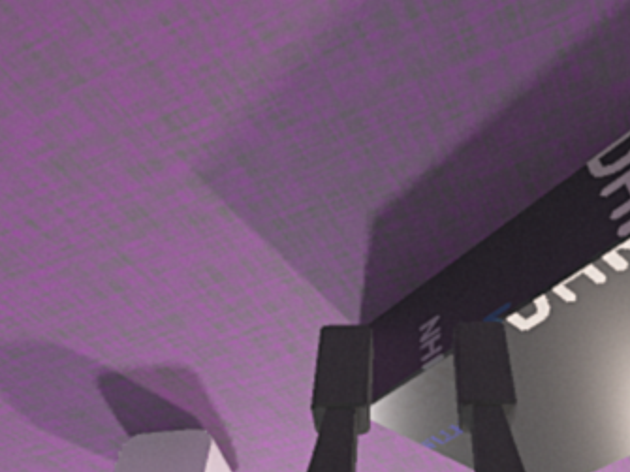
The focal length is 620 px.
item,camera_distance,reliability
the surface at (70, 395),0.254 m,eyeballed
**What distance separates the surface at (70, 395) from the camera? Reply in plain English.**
The distance between the lens and the surface at (70, 395) is 0.212 m.

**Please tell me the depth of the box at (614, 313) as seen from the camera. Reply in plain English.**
The camera sees the box at (614, 313) at a depth of 0.129 m.

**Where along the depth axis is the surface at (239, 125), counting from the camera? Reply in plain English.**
The distance between the lens and the surface at (239, 125) is 0.139 m.

